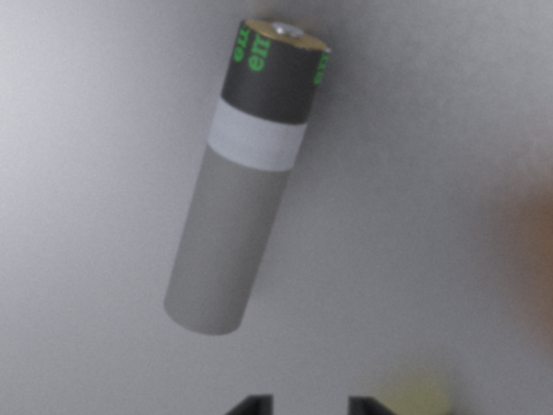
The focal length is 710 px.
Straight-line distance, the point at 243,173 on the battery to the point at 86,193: 4.2 cm.
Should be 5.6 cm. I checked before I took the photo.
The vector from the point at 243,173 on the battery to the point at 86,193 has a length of 5.6 cm.
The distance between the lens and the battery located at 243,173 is 18.2 cm.
